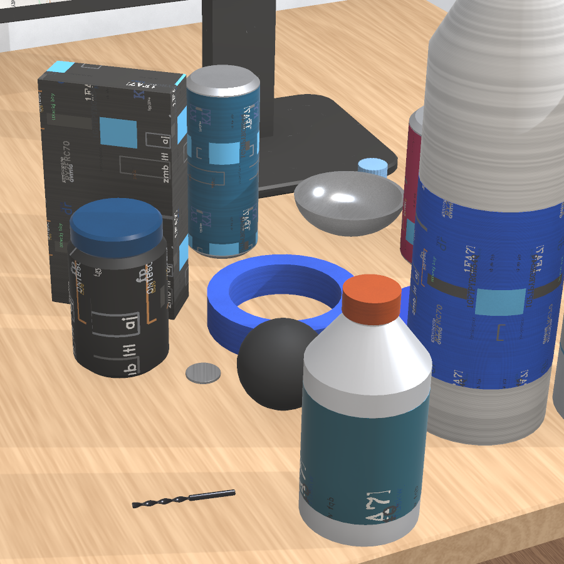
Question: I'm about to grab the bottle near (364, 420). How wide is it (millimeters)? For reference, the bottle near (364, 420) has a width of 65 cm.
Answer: That 65 cm doesn't fit this picture. I'd estimate 65 mm.

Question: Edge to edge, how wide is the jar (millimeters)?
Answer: 61 mm

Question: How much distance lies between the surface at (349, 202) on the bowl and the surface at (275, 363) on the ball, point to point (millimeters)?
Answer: 301 mm

